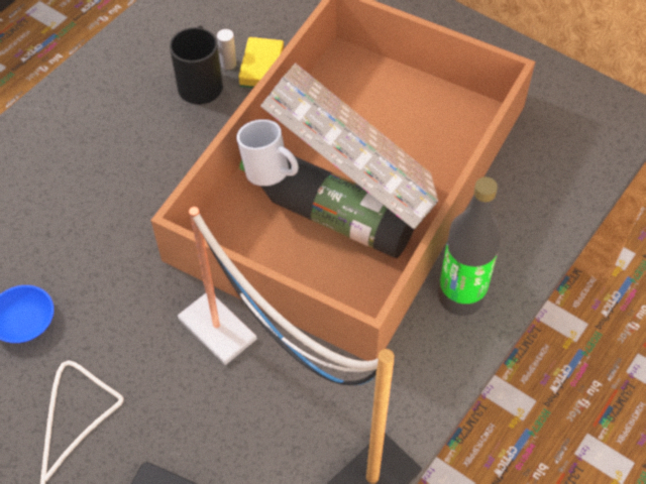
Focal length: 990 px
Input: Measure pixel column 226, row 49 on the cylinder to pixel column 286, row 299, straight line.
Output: 0.56 m
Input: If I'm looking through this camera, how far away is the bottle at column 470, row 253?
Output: 1.43 m
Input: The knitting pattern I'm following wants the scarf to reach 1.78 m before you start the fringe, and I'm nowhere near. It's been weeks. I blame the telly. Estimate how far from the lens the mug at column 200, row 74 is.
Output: 1.76 m
